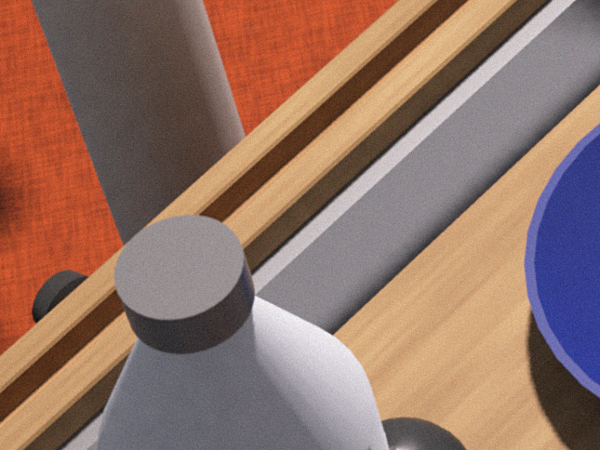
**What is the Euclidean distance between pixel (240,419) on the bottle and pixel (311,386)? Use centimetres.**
roughly 2.1cm

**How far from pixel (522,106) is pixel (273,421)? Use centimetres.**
roughly 35.4cm

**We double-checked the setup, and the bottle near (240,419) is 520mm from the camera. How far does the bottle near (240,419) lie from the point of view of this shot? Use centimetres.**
52cm

